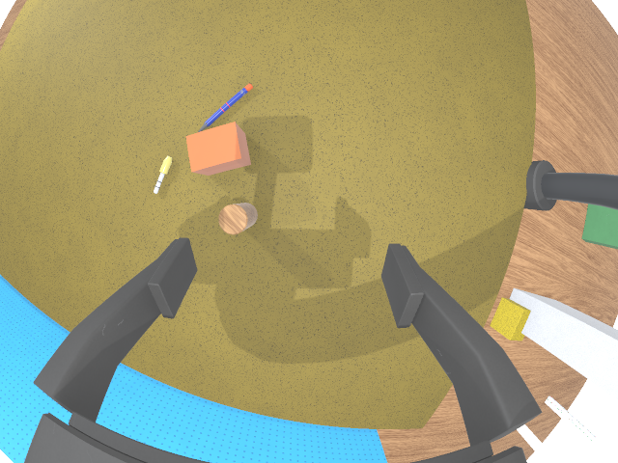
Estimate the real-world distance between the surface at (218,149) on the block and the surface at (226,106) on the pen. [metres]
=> Approx. 0.082m.
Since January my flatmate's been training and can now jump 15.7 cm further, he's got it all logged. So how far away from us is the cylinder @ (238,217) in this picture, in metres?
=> Approx. 0.253m.
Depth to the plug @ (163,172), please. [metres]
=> Approx. 0.295m.
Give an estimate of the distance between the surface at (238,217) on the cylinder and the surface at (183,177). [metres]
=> Approx. 0.122m.
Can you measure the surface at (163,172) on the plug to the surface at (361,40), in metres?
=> Approx. 0.327m.
